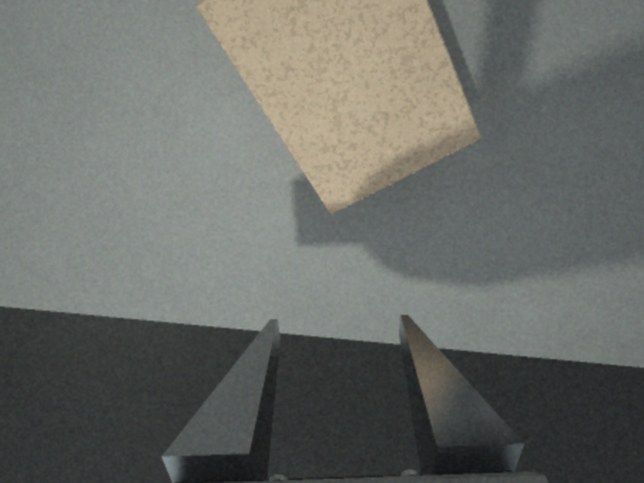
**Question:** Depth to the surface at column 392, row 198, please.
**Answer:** 0.243 m

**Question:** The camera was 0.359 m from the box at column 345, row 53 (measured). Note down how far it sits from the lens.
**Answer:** 0.359 m

